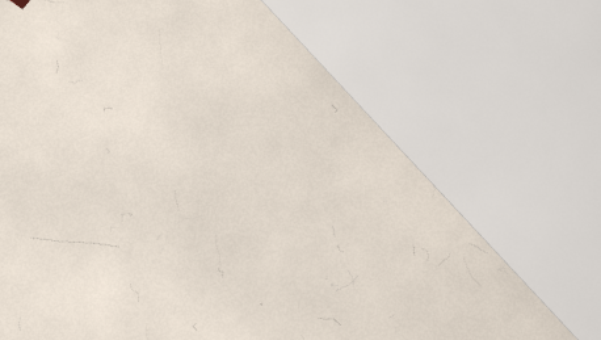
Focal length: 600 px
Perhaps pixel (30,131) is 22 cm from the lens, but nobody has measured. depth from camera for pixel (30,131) Its depth is about 20 cm.
